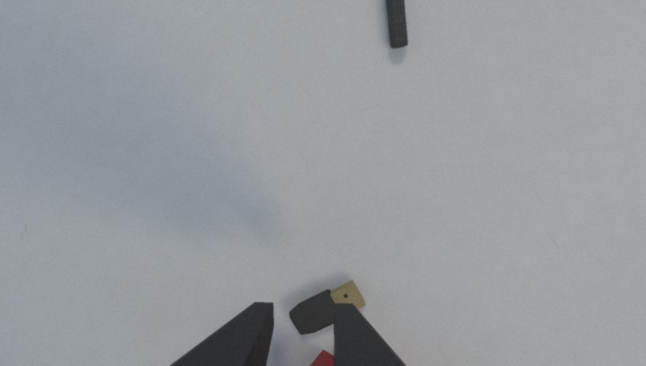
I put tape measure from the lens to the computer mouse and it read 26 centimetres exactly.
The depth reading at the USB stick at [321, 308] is 15 centimetres.
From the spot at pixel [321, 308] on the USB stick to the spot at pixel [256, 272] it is 3 centimetres.
